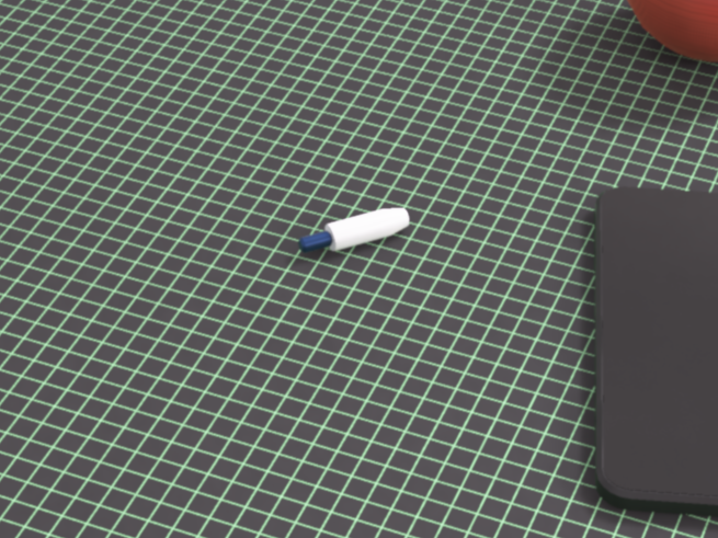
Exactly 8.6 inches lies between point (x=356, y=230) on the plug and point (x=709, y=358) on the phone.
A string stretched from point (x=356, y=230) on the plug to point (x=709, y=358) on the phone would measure 8.6 inches.
